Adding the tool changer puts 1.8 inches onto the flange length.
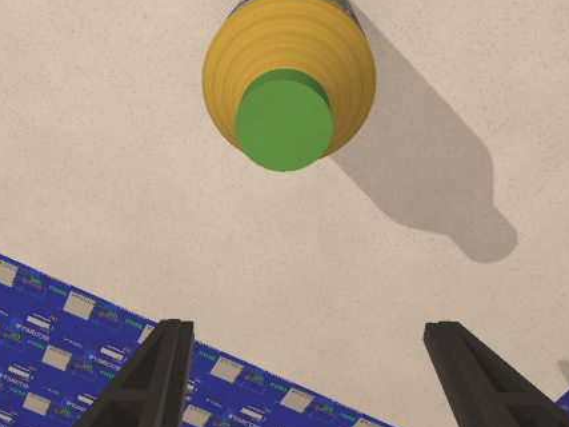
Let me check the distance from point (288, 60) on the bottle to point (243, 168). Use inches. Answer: 6.4 inches
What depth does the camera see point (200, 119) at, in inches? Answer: 12.4 inches
